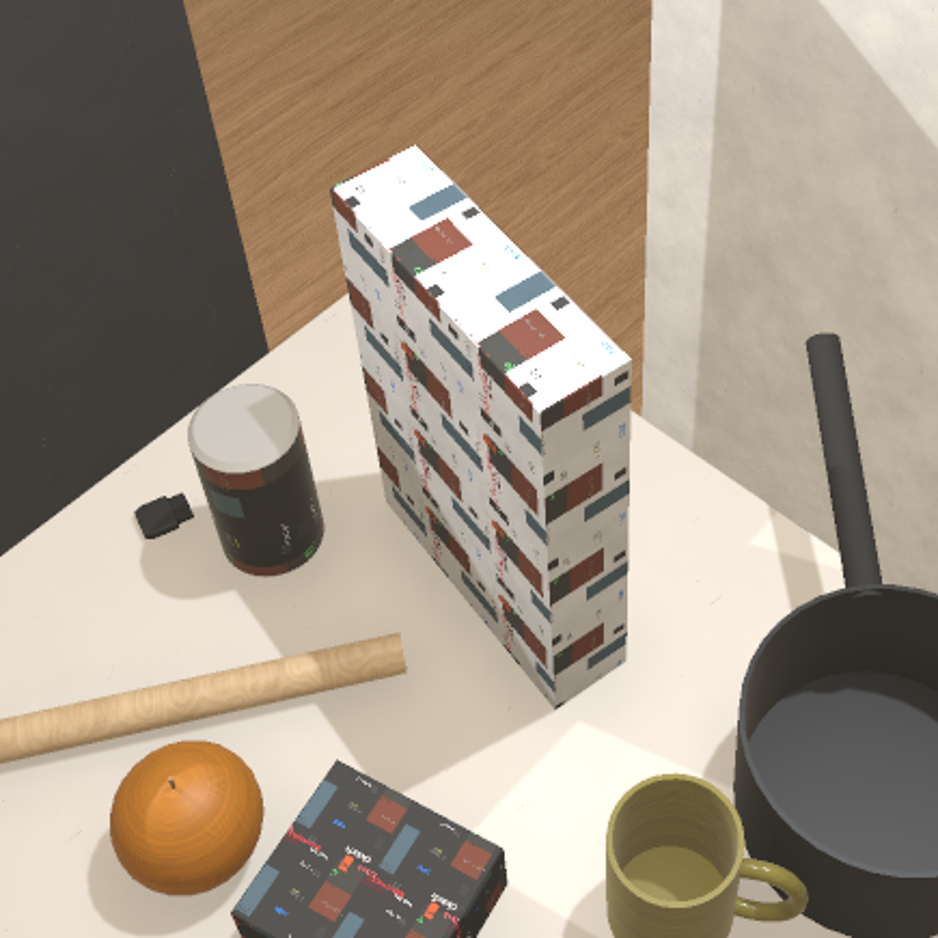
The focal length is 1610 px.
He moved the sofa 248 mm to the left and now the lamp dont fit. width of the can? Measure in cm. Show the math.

Distance from the camera ≈ 96.9 cm
Edge pixels: (205, 496), (310, 464)
Size in pixels = sqrt((310 - 205)^2 + (496 - 464)^2) = 110 px
True size = distance from the camera * size in pixels / focal length = 96.9 * 110 / 1610 = 6.6 cm
